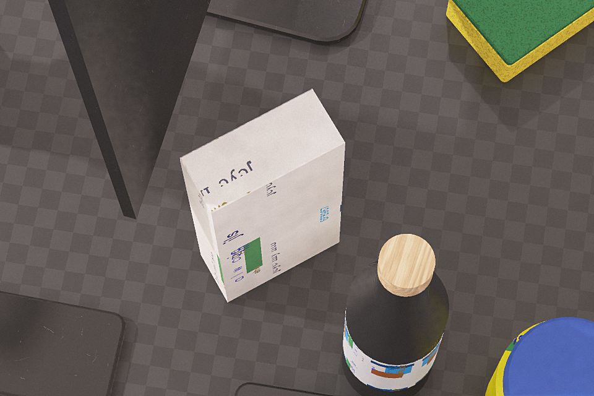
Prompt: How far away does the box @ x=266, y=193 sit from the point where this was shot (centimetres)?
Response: About 92.4 cm.

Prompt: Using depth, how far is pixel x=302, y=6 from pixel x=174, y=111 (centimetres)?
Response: About 11.8 cm.

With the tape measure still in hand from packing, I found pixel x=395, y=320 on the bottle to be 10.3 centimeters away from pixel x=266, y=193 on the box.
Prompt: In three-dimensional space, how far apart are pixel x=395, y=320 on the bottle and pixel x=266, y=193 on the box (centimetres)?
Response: 10.3 cm.

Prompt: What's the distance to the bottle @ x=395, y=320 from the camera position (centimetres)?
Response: About 90.5 cm.

